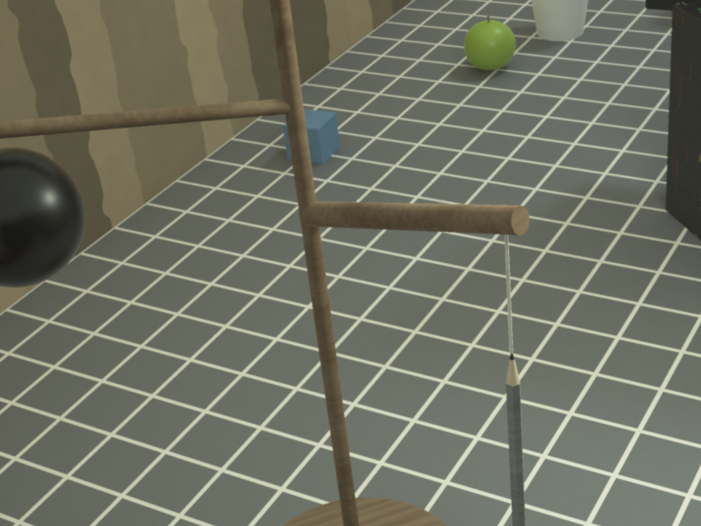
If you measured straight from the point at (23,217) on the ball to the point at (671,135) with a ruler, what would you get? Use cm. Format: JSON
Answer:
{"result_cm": 69.3}
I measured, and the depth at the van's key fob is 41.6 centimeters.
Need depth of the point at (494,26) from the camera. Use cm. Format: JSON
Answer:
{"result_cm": 142.8}
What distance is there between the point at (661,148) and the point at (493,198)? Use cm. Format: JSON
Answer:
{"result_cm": 19}
